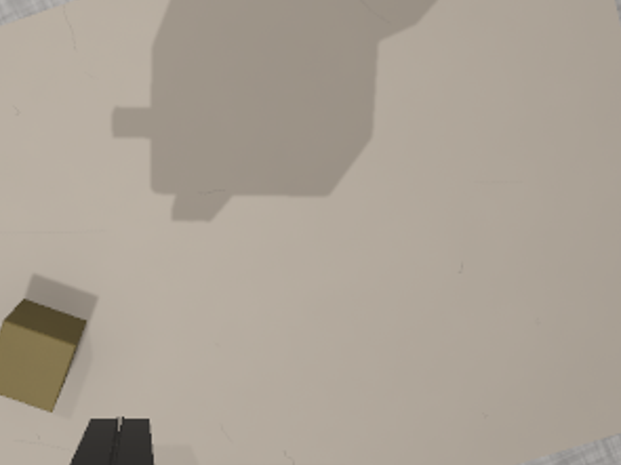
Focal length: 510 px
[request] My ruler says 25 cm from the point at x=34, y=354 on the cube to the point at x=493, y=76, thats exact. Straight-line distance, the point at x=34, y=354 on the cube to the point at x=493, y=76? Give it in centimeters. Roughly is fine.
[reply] 25 cm
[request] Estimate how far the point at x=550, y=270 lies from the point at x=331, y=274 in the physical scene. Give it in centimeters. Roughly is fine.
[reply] 11 cm
